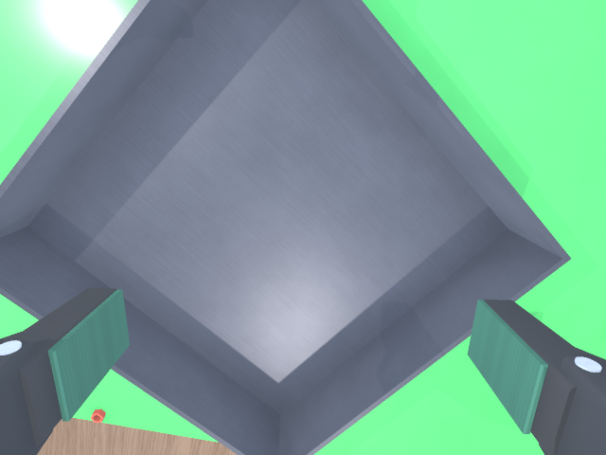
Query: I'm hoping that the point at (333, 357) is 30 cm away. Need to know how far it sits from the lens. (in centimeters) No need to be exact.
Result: 29 cm
